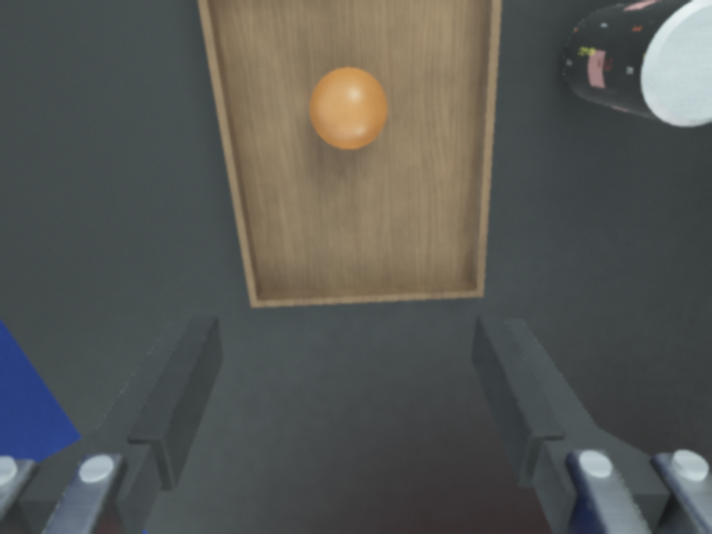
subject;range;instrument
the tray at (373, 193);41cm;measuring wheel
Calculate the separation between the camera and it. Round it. 41cm
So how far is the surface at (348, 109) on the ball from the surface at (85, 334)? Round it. Approximately 35cm
